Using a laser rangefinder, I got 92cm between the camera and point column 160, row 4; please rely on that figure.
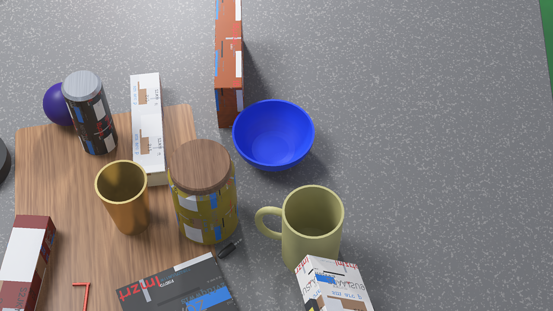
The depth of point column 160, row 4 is 92cm.
